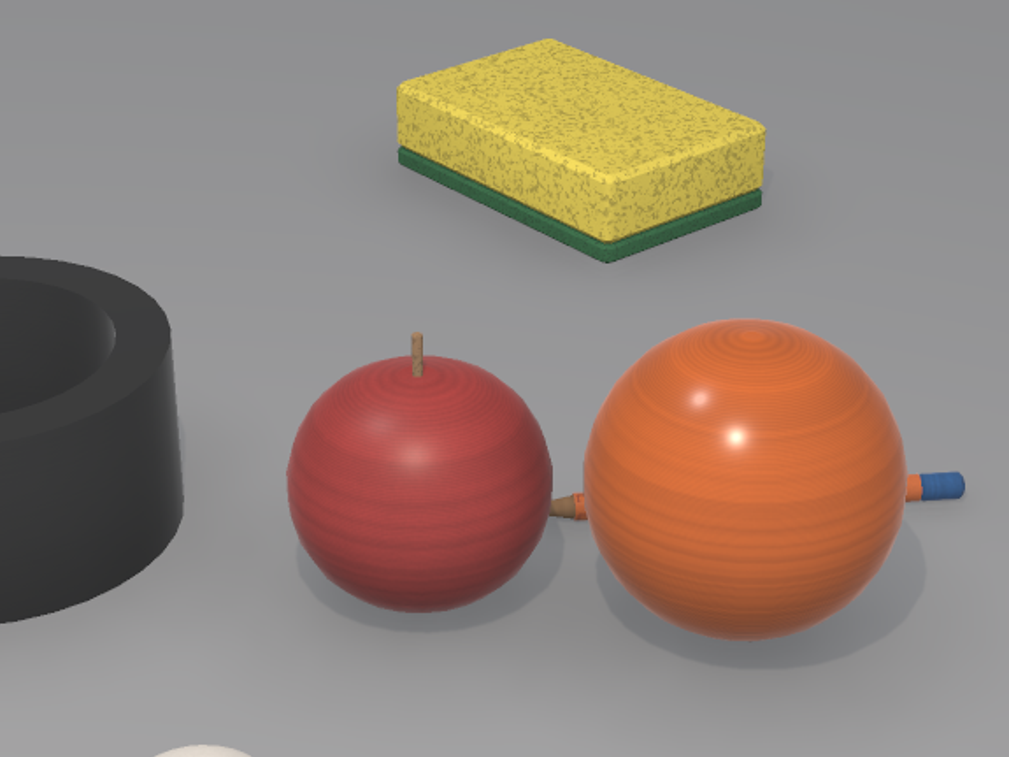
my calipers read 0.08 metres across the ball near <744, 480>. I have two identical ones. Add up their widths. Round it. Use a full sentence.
It works out to 0.16 metres.
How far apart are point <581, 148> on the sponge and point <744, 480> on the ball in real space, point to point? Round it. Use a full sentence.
A string stretched from point <581, 148> on the sponge to point <744, 480> on the ball would measure 0.28 metres.
